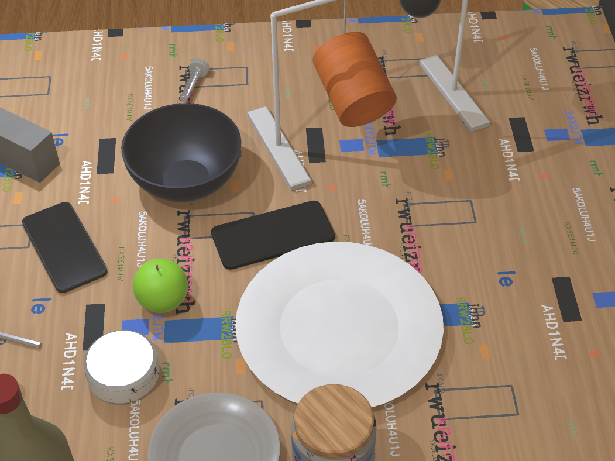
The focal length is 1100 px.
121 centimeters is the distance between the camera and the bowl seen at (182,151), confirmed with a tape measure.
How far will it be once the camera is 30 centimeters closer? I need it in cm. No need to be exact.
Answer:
91 centimeters
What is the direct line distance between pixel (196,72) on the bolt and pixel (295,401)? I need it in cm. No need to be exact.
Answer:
46 centimeters
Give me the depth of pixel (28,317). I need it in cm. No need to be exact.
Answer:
107 centimeters
